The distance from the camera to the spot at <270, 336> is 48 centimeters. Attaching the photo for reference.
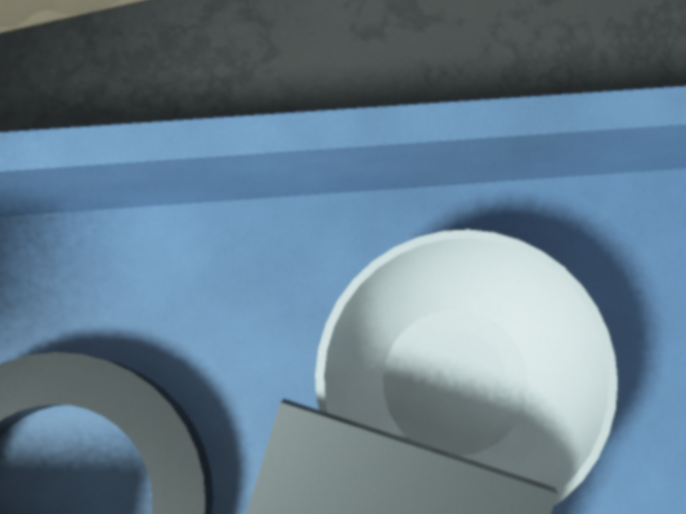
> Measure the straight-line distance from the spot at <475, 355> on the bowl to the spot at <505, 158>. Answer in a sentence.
It comes to 9.6 centimeters.
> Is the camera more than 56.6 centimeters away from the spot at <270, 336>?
No
